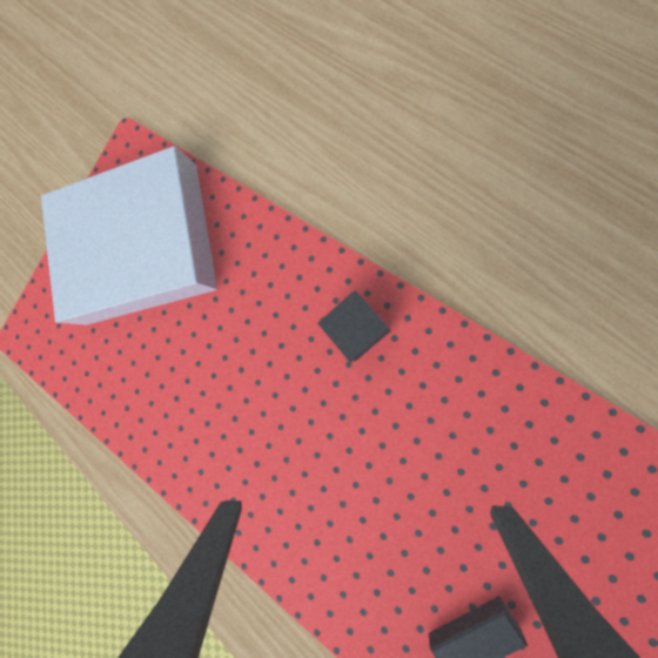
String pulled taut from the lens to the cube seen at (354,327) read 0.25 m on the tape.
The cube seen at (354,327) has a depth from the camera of 0.25 m.
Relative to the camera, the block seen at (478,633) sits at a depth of 0.237 m.
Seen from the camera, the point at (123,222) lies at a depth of 0.305 m.
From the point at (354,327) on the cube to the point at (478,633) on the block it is 0.225 m.
